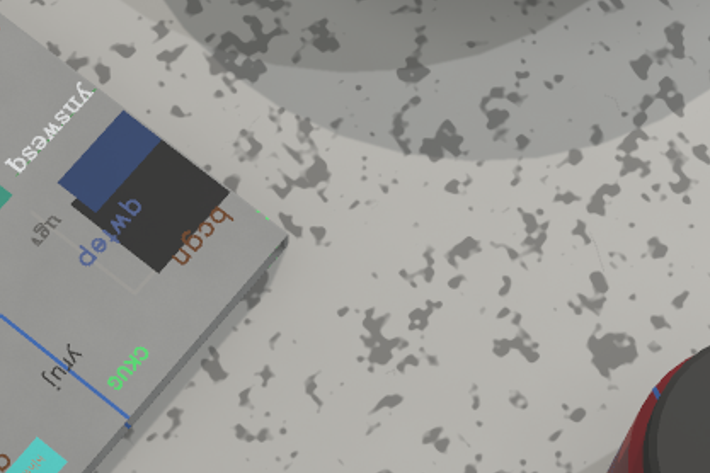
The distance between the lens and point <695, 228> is 84.4 cm.
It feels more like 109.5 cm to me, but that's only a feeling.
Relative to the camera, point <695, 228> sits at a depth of 84.4 cm.
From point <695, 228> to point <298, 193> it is 12.8 cm.
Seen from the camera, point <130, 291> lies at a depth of 81.6 cm.
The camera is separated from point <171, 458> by 81 cm.
